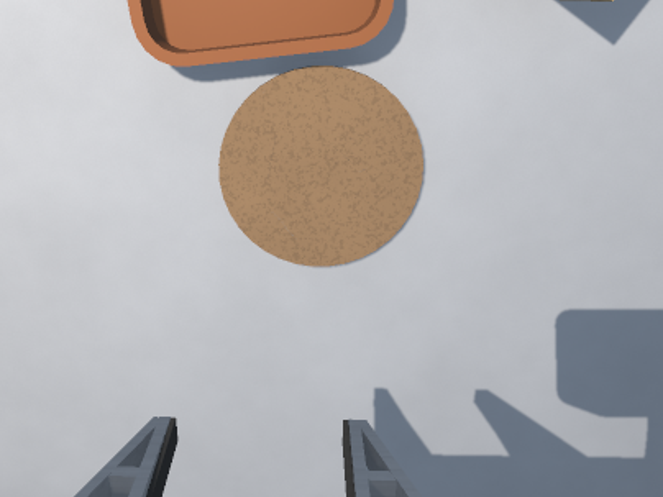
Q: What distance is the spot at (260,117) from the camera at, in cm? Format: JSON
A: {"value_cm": 28.6}
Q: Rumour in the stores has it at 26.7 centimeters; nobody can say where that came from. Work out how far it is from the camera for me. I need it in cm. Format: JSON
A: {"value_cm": 28.6}
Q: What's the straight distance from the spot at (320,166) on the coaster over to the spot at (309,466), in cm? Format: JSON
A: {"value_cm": 17.9}
